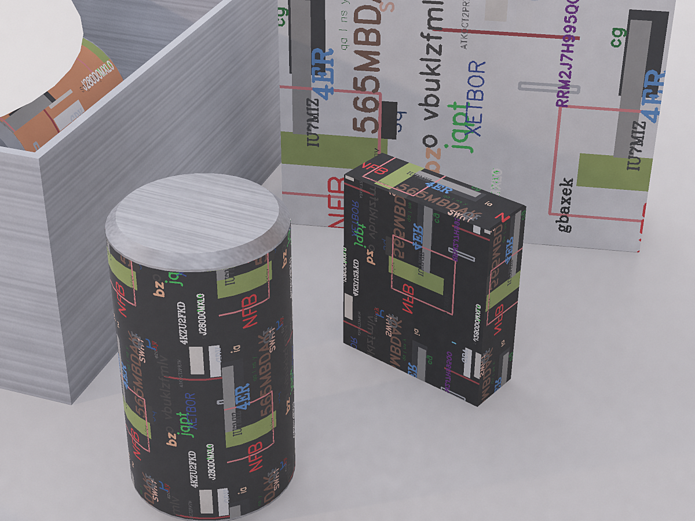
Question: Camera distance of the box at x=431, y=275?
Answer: ~0.548 metres.

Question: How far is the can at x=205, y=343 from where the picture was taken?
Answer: ~0.452 metres.

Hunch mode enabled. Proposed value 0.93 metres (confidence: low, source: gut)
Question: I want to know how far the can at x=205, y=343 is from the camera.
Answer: ~0.452 metres.

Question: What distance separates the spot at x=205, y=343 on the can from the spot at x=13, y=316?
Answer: ~0.133 metres.

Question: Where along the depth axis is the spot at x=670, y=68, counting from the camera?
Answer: ~0.881 metres.

